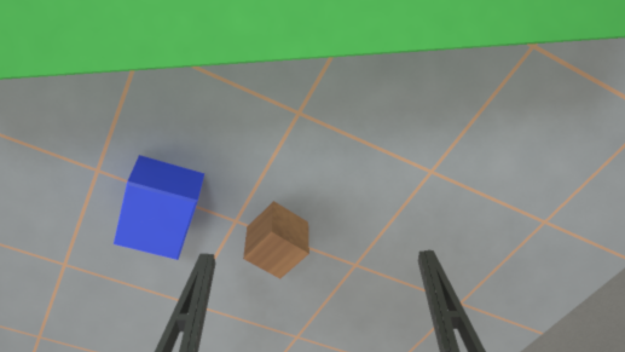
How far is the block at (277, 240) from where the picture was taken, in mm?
Its depth is about 188 mm.

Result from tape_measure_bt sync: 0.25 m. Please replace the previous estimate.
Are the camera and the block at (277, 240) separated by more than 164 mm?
yep

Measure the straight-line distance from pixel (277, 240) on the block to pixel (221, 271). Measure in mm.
It comes to 63 mm.

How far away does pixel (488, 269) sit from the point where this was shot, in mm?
It's 300 mm away.

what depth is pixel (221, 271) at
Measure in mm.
It's 296 mm away.

